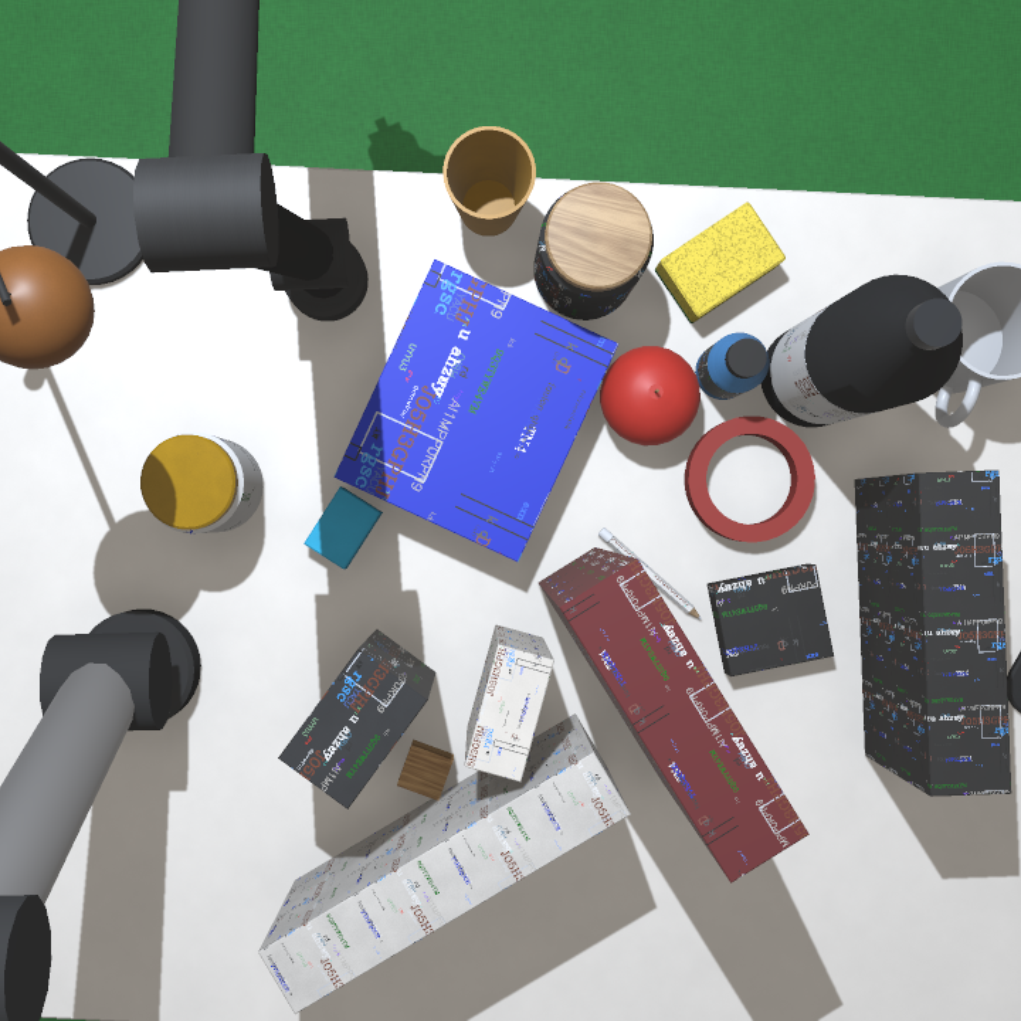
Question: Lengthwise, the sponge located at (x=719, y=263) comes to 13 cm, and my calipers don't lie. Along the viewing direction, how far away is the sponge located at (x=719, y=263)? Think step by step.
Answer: Real size = 13.0 cm (your figure)
Endpoints: (671, 295), (767, 230)
Size in pixels = sqrt((767 - 671)^2 + (295 - 230)^2) = 116 px
Focal length ≈ 1320 px
Depth = focal length * real size / size in pixels = 1320 * 13.0 / 116 = 147.9 cm
